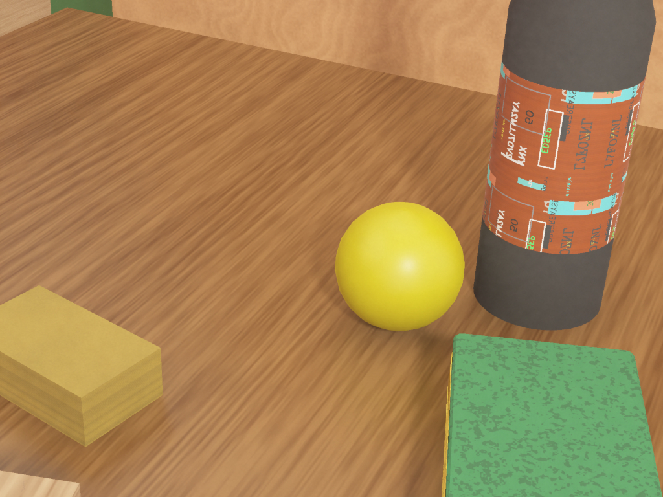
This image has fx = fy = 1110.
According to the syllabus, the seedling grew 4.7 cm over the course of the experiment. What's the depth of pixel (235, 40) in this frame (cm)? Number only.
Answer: 90.1
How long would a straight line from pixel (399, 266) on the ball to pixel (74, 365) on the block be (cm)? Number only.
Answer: 13.7
